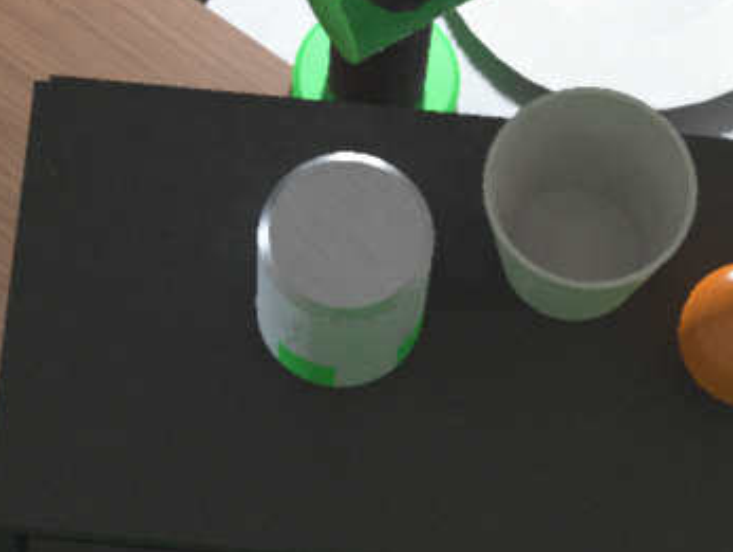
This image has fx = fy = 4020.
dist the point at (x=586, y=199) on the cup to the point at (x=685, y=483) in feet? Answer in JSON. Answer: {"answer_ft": 0.4}
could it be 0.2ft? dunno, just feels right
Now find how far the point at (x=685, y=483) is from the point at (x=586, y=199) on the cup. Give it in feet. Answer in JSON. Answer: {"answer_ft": 0.4}
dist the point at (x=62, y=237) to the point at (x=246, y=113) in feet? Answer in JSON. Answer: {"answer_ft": 0.3}
